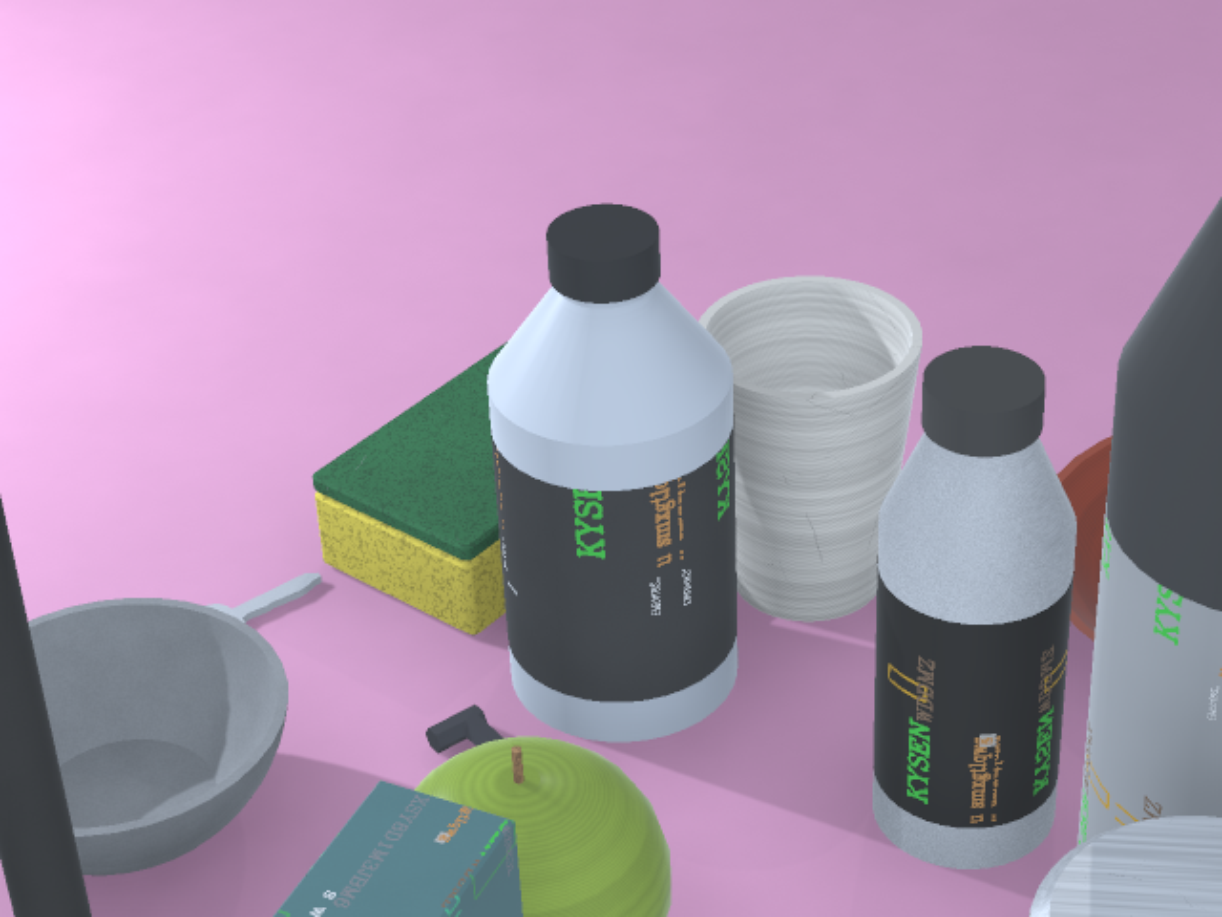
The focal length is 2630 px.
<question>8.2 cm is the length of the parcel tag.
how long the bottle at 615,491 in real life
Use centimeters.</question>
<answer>15.6 cm.</answer>
